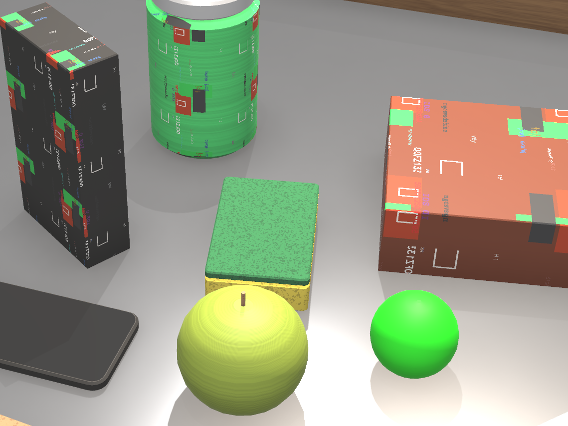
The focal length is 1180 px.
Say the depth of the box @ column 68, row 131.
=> 0.772 meters
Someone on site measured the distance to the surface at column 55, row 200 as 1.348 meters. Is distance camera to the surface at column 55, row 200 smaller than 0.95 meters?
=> no
